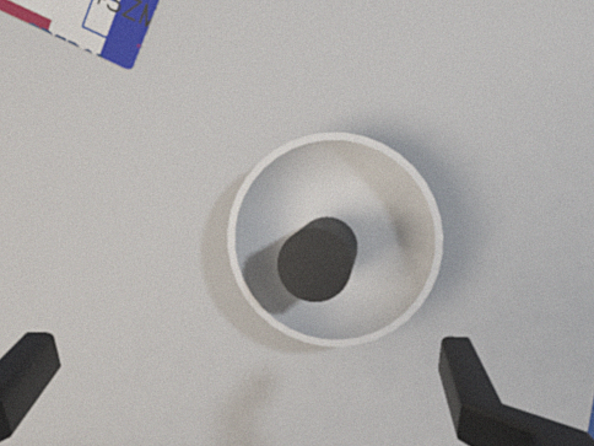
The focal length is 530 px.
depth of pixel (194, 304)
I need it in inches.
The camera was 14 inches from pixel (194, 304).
14 inches
